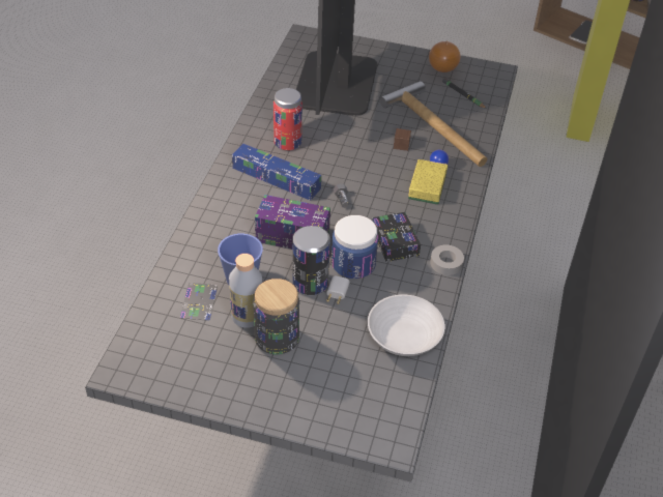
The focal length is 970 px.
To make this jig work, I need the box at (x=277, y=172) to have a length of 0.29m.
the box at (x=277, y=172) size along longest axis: 0.19m.
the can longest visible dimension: 0.13m.
